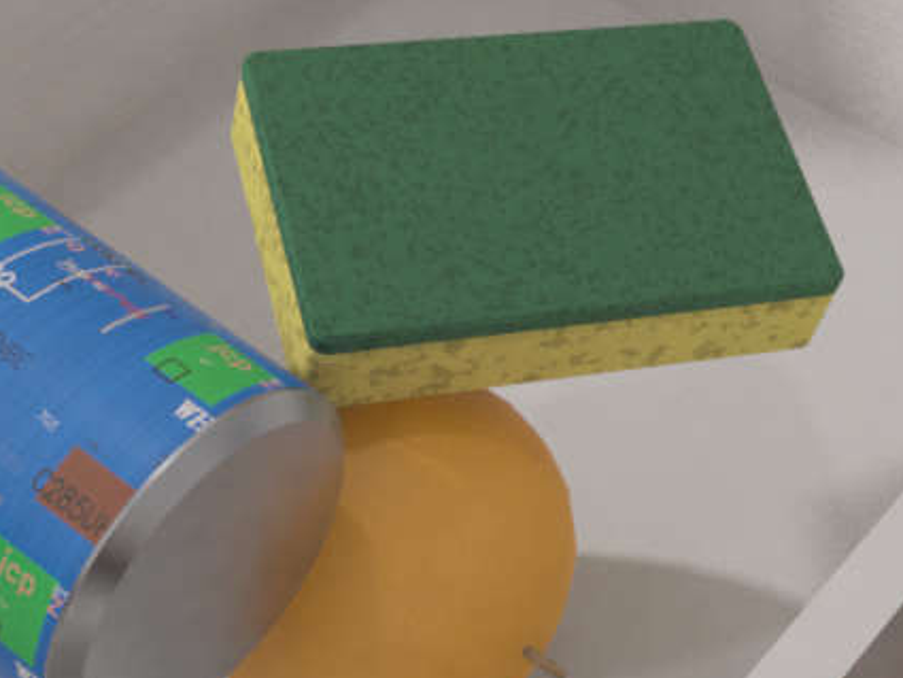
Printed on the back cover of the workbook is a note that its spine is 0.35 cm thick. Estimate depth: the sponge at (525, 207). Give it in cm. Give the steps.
Actual span ≈ 11.6 cm
Endpoints: (255, 234), (798, 166)
Span in the image = √((798 − 255)² + (234 − 166)²) = 547 px
Focal length ≈ 2230 px
Distance from the camera = focal length × actual span ÷ span in the image = 2230 × 11.6 ÷ 547 = 47.3 cm
